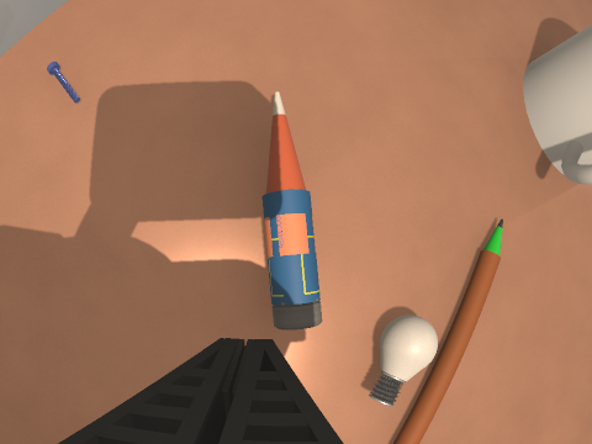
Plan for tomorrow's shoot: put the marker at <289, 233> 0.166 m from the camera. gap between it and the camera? It's about 0.134 m away.
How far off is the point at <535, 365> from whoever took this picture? It's about 0.177 m away.
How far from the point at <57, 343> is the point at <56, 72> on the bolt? My estimate is 0.114 m.
